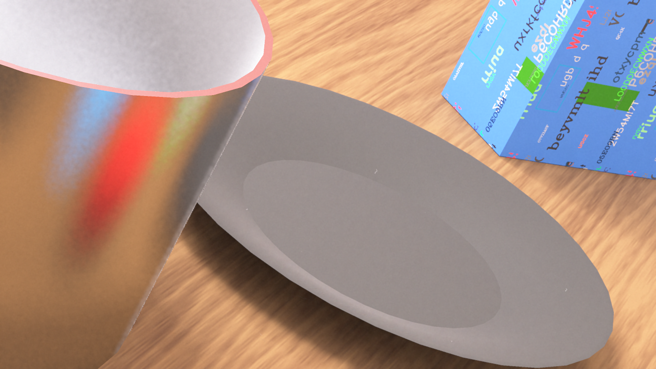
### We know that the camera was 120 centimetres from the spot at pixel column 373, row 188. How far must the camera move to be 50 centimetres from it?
That comes to 70 centimetres.

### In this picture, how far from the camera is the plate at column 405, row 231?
The camera sees the plate at column 405, row 231 at a depth of 116.8 centimetres.

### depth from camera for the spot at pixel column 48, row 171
The depth at the spot at pixel column 48, row 171 is 80.2 centimetres.

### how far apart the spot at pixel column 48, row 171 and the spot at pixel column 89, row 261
The direct distance between the spot at pixel column 48, row 171 and the spot at pixel column 89, row 261 works out to 5.7 centimetres.

